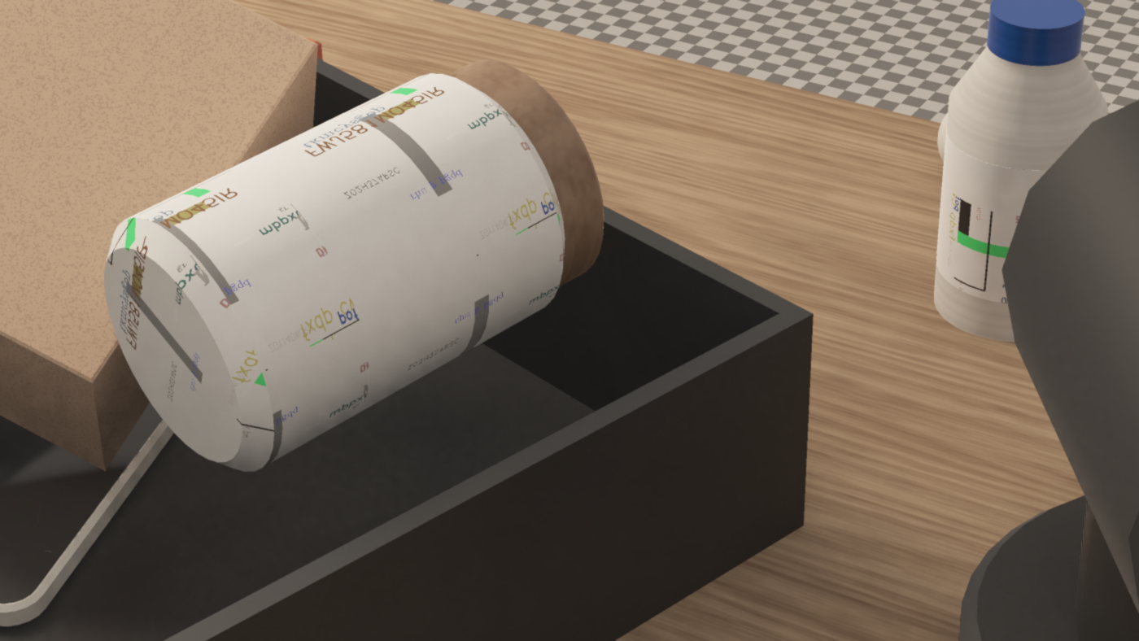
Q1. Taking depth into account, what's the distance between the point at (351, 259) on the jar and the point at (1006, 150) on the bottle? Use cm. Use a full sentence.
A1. Taking depth into account, the point at (351, 259) on the jar and the point at (1006, 150) on the bottle are 24.3 cm apart.

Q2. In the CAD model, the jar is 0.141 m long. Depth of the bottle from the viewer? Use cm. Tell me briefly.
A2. The camera is separated from the bottle by 75.6 cm.

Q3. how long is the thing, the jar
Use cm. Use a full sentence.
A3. The span of the jar along its longest direction is 14.1 cm.

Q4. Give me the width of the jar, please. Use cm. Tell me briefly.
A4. In reality, the jar is 7.4 cm wide.

